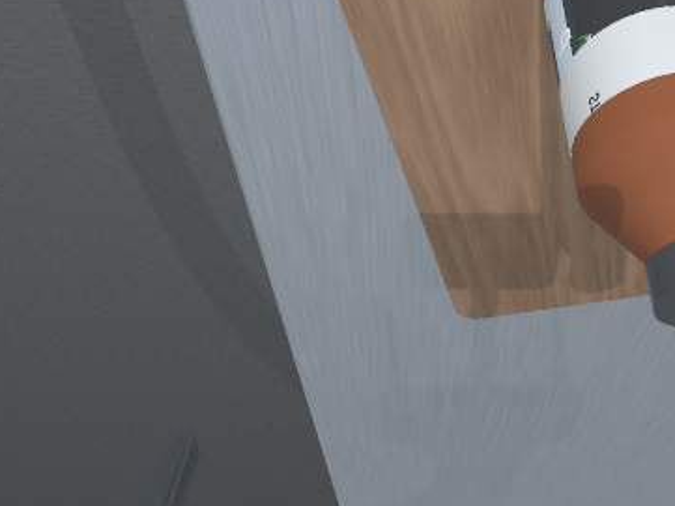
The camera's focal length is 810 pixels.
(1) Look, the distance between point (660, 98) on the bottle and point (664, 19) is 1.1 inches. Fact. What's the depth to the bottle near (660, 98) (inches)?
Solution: about 8.2 inches
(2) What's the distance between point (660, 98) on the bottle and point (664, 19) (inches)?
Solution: 1.1 inches
